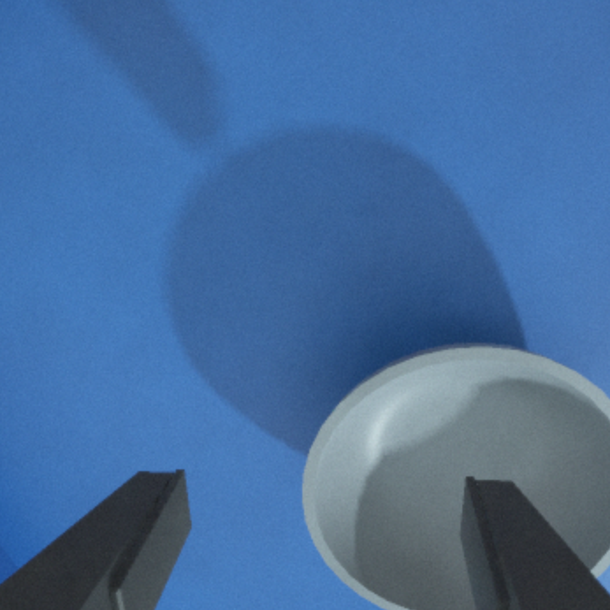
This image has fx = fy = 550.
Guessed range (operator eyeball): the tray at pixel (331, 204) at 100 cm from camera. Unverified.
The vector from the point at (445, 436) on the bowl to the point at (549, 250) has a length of 5.8 cm.
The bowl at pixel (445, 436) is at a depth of 15.1 cm.
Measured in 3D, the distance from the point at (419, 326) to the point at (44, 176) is 10.3 cm.
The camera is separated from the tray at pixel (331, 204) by 14.1 cm.
